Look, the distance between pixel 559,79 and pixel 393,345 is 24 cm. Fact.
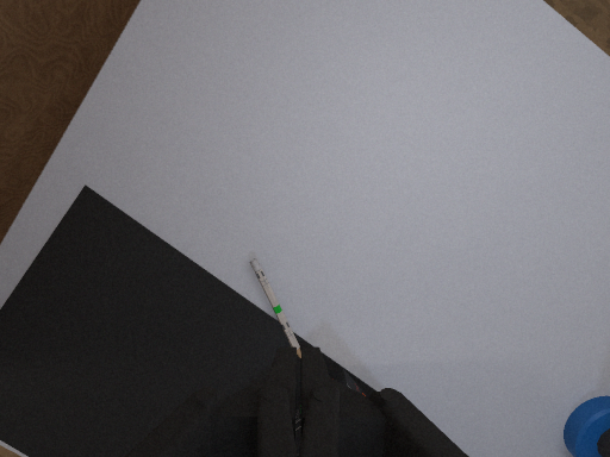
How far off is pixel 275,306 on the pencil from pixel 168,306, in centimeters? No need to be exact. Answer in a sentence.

The Euclidean distance from pixel 275,306 on the pencil to pixel 168,306 measures 9 cm.

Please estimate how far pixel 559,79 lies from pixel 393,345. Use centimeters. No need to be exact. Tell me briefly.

The straight-line distance between pixel 559,79 and pixel 393,345 is 24 cm.

